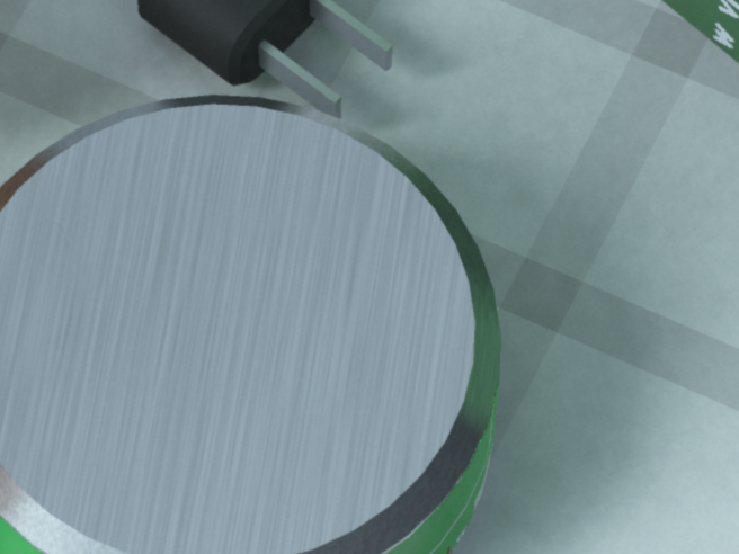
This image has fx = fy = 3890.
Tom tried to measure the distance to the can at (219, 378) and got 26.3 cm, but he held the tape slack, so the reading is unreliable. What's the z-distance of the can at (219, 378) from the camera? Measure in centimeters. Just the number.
57.5
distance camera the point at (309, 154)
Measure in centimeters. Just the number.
59.2
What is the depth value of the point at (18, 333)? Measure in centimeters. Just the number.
57.8
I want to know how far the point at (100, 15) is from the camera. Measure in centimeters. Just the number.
64.4
